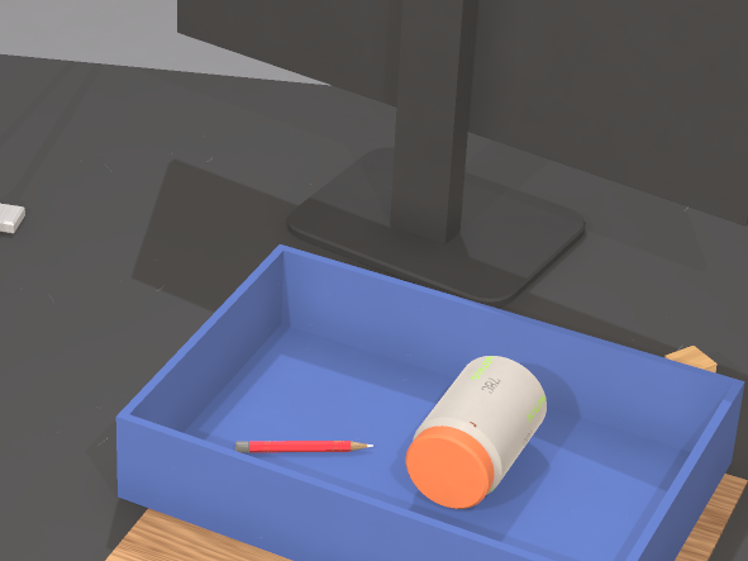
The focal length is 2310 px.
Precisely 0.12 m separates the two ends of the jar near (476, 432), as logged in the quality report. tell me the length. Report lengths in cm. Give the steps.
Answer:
Actual span = 12.0 cm (given)
So the length is 12.0 cm.
